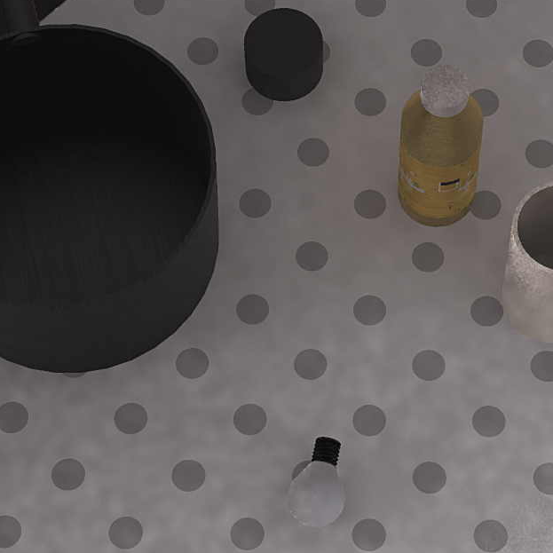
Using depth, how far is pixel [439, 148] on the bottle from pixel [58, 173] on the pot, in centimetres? 28
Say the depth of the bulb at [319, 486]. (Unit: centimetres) 159
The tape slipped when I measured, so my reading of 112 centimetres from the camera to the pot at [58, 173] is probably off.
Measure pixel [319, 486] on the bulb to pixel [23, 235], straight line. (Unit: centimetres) 27
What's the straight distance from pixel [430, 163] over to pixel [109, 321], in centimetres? 23
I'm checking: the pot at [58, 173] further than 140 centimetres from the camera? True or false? True
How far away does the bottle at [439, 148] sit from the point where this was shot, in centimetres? 159
